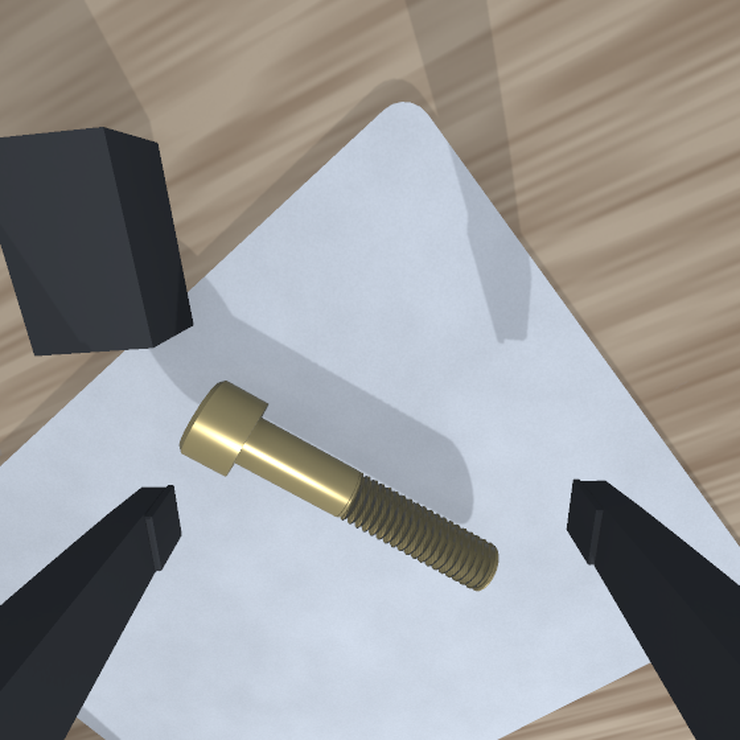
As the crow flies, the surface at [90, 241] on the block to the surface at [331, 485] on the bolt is 0.089 m.
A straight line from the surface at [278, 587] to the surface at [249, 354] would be 0.089 m long.
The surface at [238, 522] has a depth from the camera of 0.17 m.
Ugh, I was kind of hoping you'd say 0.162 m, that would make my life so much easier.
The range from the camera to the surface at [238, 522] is 0.17 m.
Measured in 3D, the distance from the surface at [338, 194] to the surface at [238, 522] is 0.114 m.
